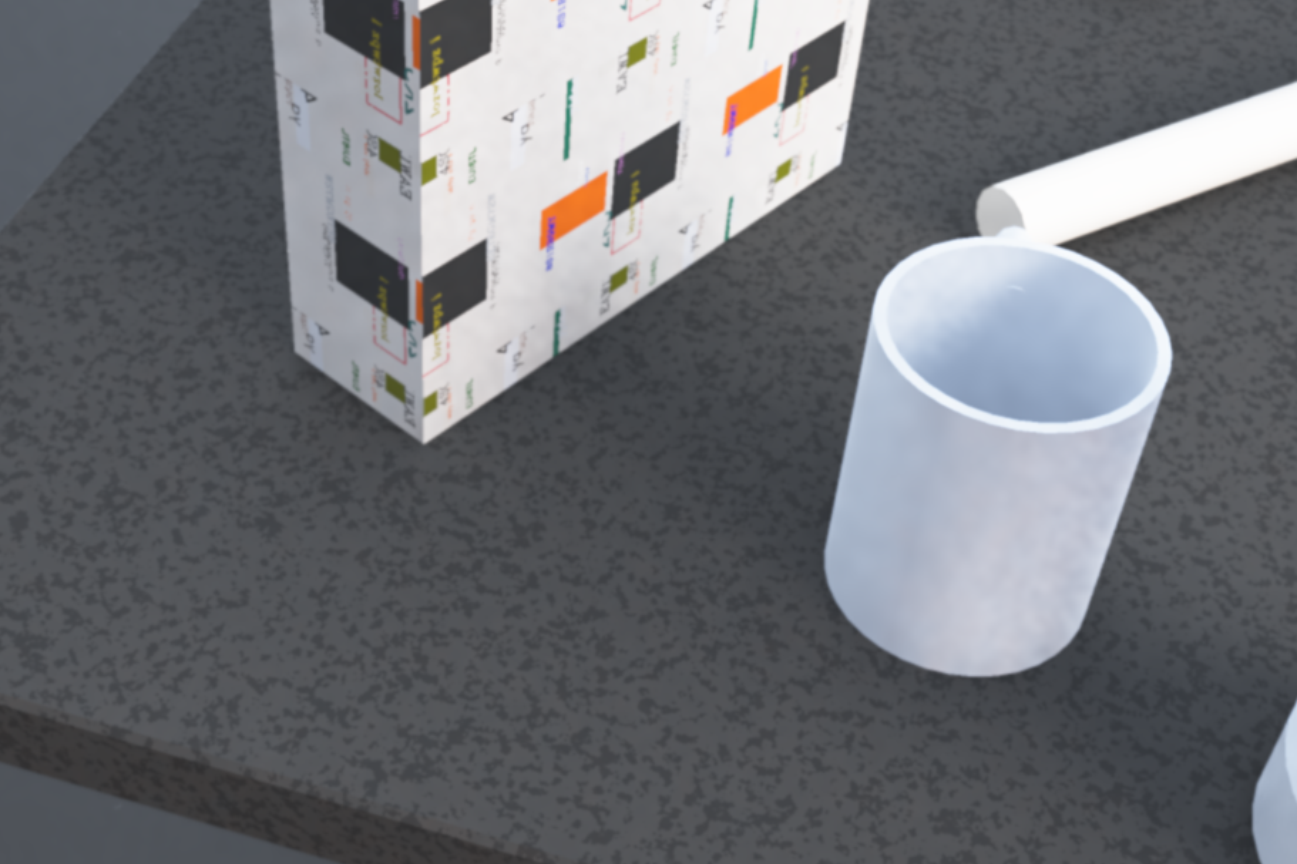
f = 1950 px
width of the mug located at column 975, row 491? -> Looks like 7cm.
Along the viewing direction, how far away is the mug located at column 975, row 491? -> Somewhere near 46.7cm.
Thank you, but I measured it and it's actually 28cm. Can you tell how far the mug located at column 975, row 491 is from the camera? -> 28cm, going by the figure you gave.
